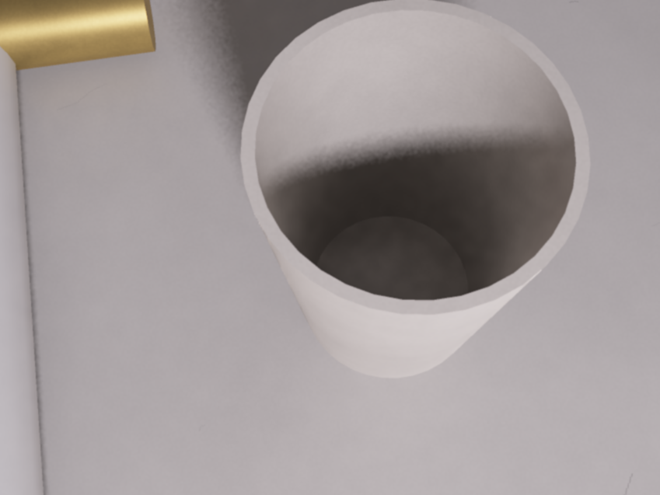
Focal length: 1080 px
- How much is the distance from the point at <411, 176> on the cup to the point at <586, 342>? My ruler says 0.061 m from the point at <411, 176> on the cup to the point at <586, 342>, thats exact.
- From what you told me, 0.061 m.
